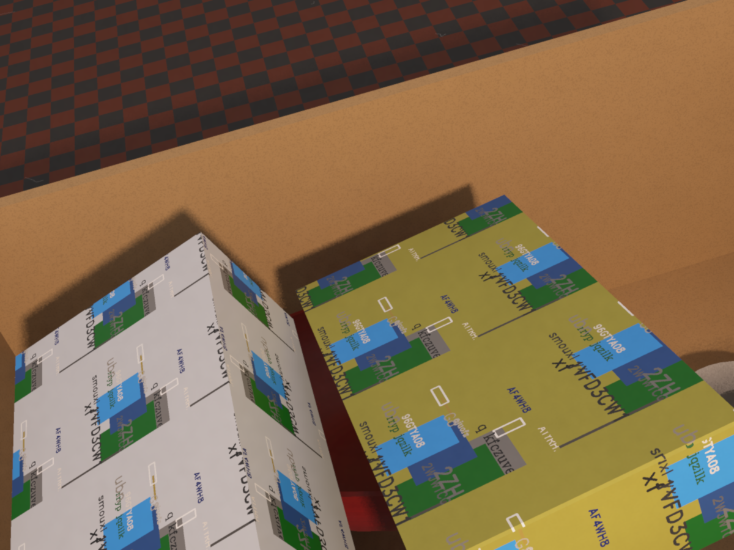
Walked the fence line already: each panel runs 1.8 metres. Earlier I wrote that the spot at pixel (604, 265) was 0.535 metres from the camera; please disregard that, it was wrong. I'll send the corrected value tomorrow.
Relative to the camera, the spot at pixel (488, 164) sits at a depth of 0.495 metres.
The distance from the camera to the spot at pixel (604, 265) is 0.562 metres.
